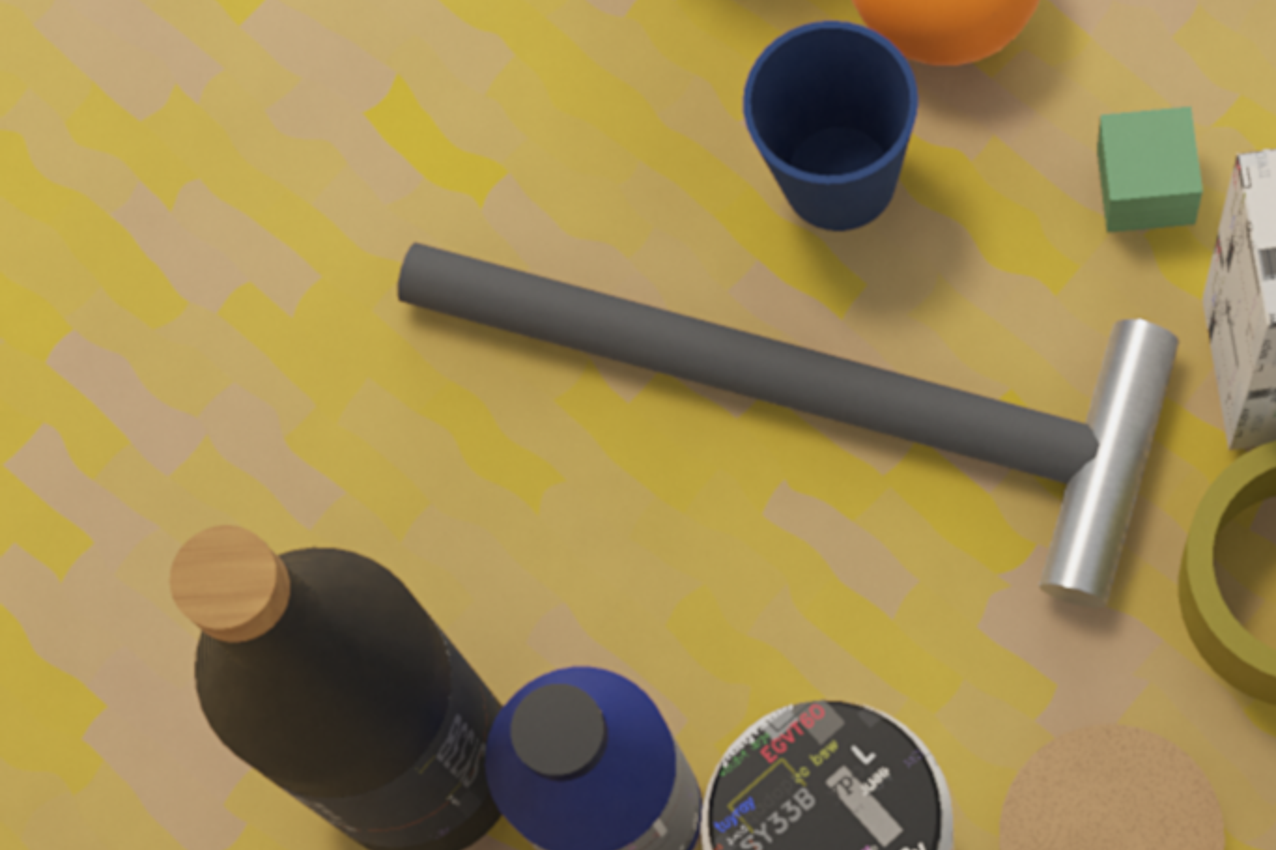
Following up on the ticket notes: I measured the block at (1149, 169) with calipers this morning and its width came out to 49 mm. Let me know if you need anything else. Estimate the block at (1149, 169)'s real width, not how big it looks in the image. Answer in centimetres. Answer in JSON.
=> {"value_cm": 4.9}
